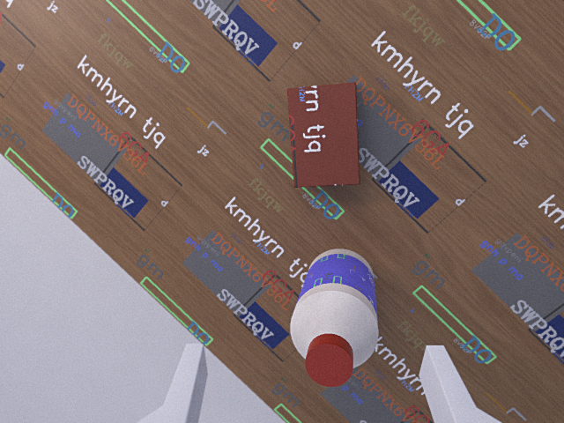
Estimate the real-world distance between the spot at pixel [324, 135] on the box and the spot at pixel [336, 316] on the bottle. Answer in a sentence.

The straight-line distance between the spot at pixel [324, 135] on the box and the spot at pixel [336, 316] on the bottle is 14.7cm.

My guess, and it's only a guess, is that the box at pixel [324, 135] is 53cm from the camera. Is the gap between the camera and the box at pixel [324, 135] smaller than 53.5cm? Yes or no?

Yes

